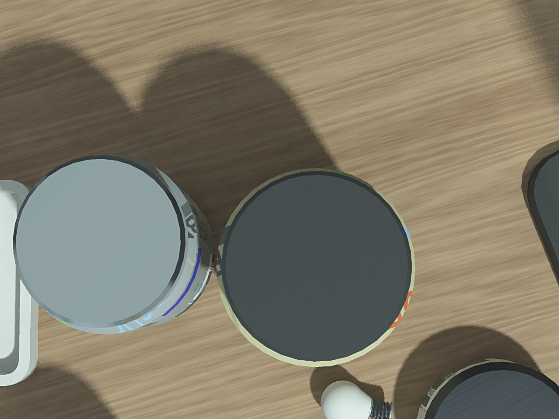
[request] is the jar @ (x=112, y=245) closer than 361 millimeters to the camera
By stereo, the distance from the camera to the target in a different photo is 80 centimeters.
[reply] no
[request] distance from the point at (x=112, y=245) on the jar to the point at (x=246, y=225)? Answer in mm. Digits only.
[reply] 59
